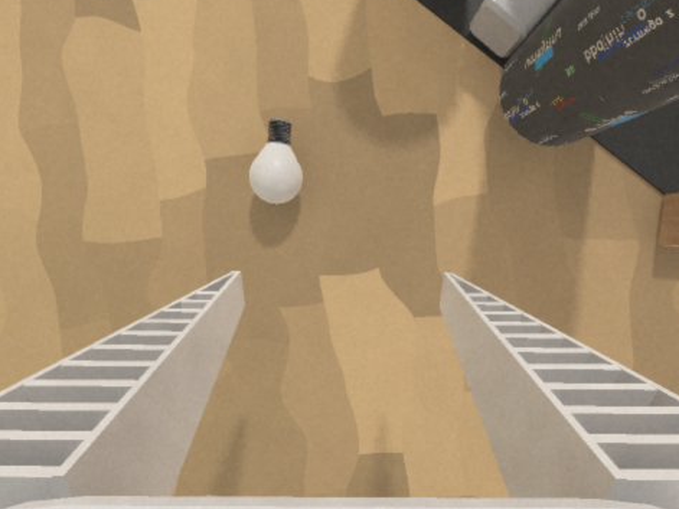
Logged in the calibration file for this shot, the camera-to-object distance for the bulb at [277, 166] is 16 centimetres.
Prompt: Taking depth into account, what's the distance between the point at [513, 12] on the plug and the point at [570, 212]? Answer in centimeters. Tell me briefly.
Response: 10.2 centimetres

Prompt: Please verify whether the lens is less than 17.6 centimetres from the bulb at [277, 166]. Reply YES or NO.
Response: YES

